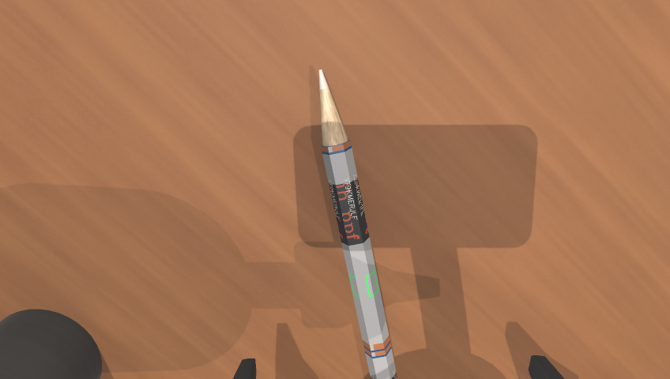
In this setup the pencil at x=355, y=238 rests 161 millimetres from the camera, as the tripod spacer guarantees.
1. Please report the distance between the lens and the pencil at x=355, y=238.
161 millimetres
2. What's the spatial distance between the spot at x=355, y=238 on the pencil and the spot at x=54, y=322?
107 millimetres
